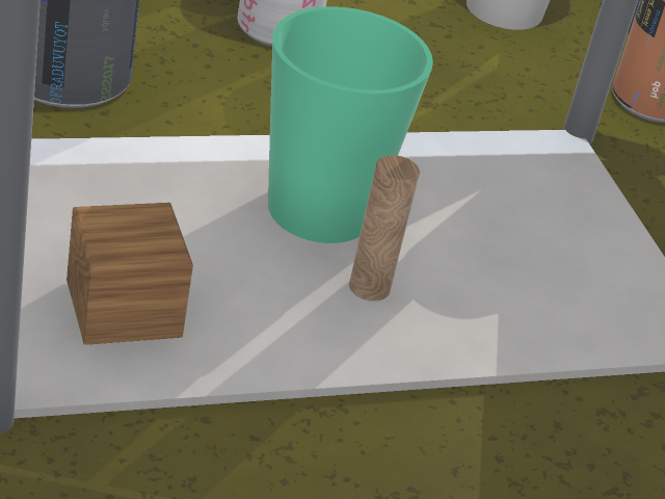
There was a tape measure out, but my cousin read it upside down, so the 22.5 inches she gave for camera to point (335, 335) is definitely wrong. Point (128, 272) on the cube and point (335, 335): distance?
About 4.5 inches.

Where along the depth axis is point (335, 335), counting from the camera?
About 30.1 inches.

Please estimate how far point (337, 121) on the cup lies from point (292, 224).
About 3 inches.

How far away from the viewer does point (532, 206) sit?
About 34.6 inches.

